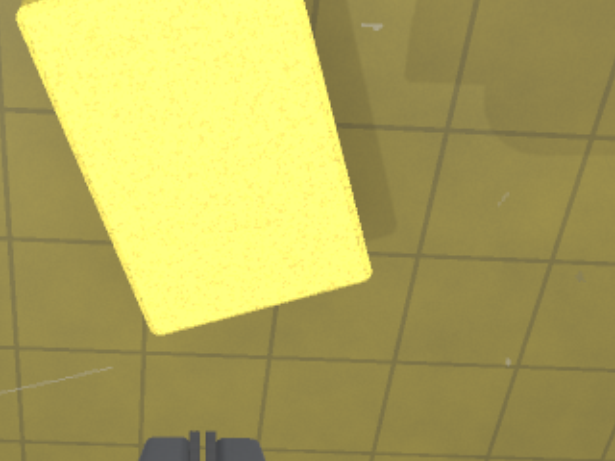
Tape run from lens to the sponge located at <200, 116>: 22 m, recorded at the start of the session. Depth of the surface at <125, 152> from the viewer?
Around 22.6 cm
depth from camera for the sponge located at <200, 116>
22 m can't be right. It looks like about 22.3 cm.
